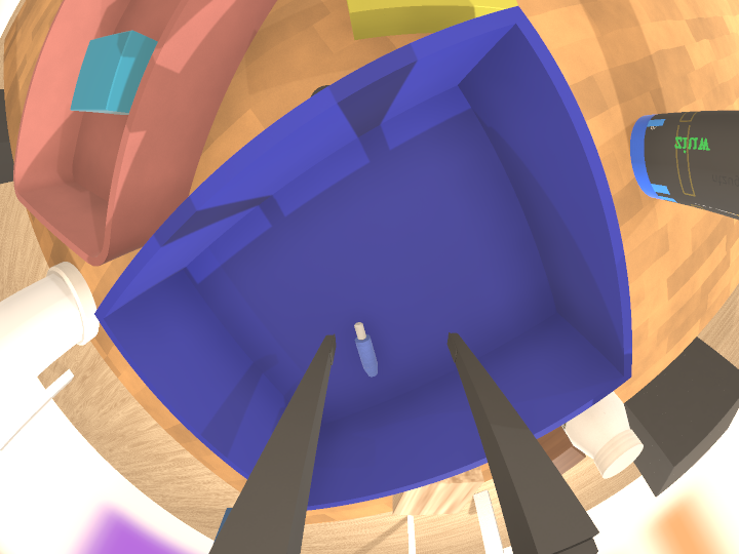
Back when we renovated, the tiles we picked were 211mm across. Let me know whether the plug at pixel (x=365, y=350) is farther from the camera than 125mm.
Yes
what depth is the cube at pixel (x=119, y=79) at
91mm
